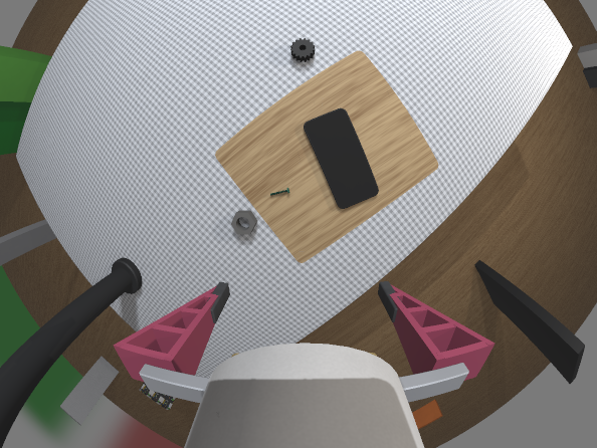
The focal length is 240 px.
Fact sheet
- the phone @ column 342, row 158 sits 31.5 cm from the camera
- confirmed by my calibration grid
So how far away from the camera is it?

31.5 cm.

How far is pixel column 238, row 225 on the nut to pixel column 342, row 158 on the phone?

About 17.8 cm.

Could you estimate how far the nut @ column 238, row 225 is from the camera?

About 34.5 cm.

